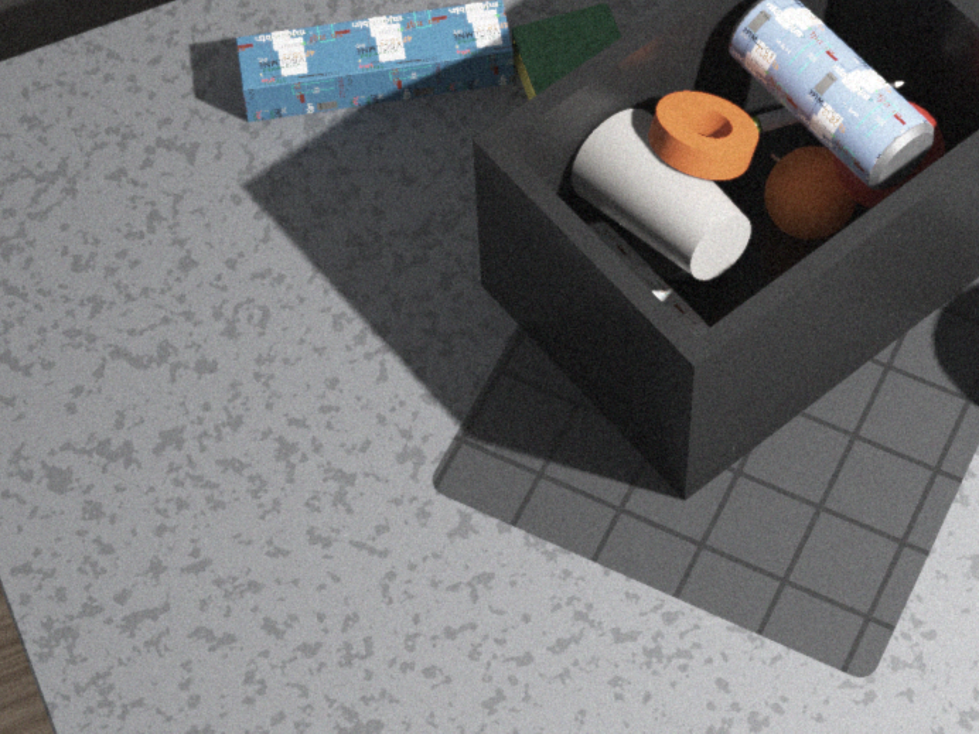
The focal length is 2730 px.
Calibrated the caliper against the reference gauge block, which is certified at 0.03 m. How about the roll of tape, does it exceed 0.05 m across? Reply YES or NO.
YES
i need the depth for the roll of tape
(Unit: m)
1.64 m
